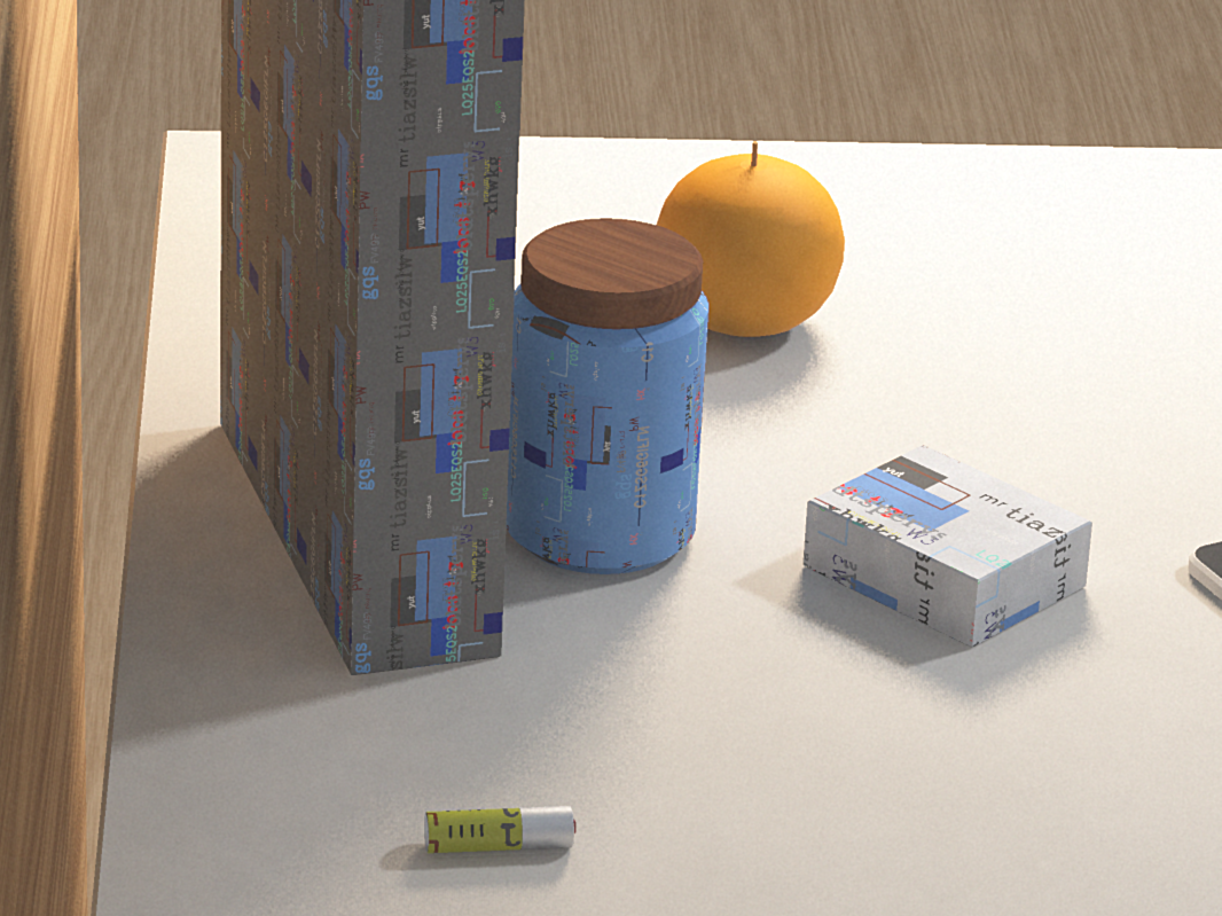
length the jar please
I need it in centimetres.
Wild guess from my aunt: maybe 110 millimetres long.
13 centimetres
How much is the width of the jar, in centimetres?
7 centimetres
